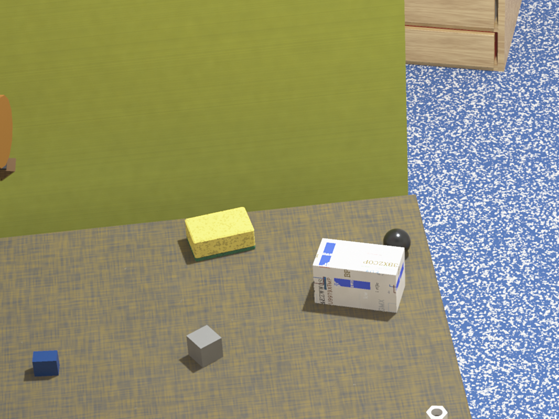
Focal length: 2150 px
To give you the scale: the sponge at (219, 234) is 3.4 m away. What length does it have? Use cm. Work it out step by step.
Distance from the camera ≈ 340.0 cm (your figure)
Endpoints: (187, 241), (252, 227)
Span in the image = sqrt((252 - 187)^2 + (241 - 227)^2) = 66 px
Actual span = distance from the camera * span in the image / focal length = 340.0 * 66 / 2150 = 10.4 cm
